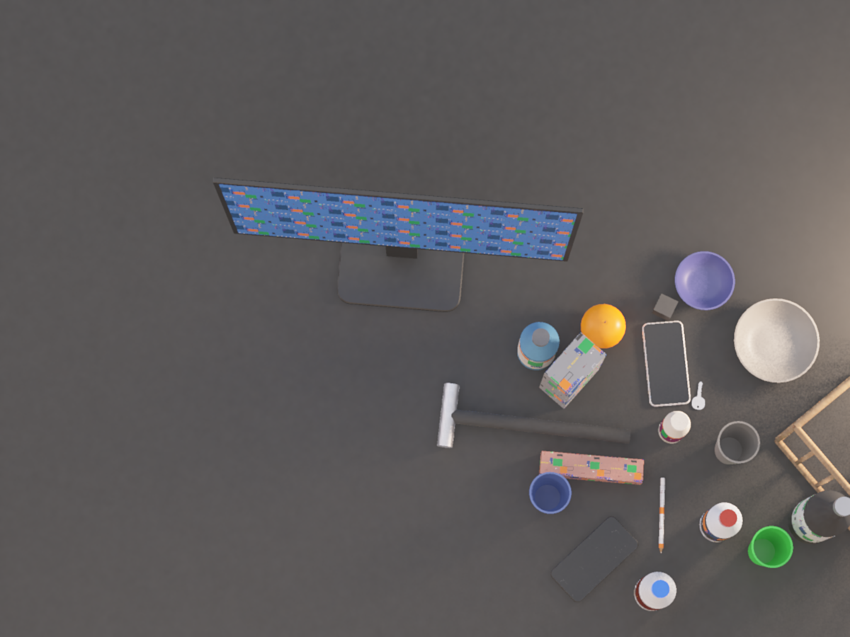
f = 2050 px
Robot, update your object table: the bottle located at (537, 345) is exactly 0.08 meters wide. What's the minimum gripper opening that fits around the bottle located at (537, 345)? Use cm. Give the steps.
Real size = 8.0 cm (as stated)
There's nothing to calculate: the width is 8.0 cm.
